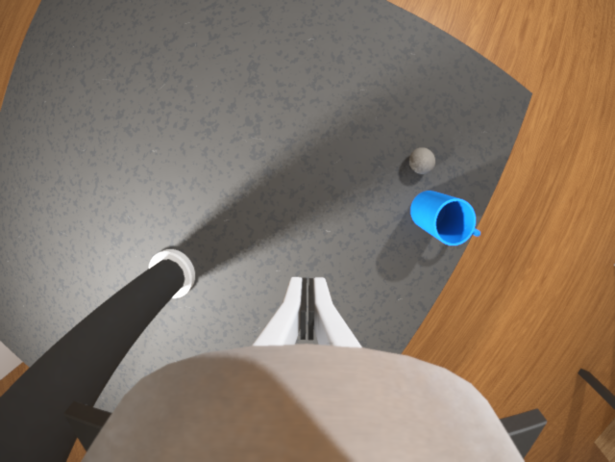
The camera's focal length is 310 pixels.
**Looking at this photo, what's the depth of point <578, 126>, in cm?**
104.2 centimeters

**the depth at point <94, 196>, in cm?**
52 centimeters

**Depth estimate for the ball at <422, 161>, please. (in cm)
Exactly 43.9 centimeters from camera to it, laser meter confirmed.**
43.9 centimeters

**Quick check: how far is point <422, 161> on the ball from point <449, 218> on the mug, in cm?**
10.6 centimeters

